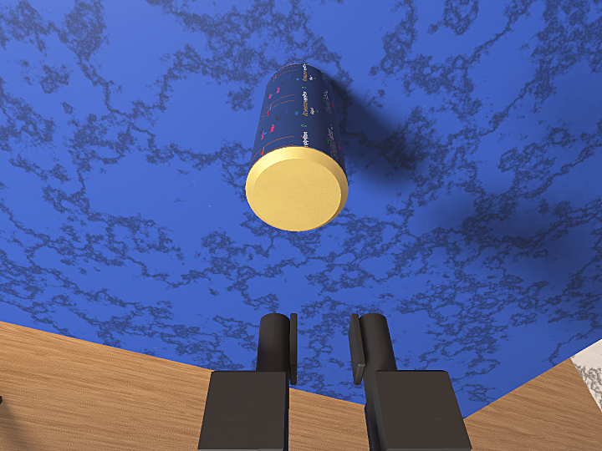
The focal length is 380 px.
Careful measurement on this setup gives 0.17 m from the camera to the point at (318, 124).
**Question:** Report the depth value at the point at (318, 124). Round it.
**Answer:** It's 0.17 m, as stated.

